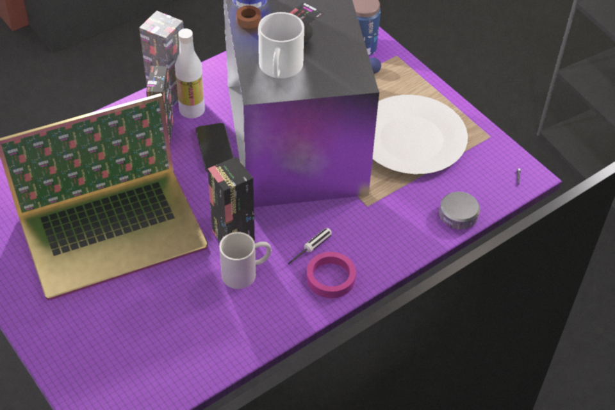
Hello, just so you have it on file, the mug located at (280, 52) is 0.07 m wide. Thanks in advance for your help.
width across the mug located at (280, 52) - 0.07 m
